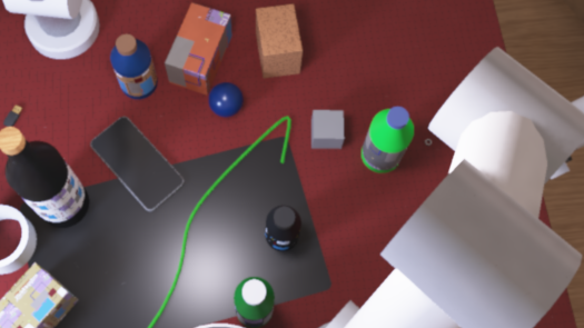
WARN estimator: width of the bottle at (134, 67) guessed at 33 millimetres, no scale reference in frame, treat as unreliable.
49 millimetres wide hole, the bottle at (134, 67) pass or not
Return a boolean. false
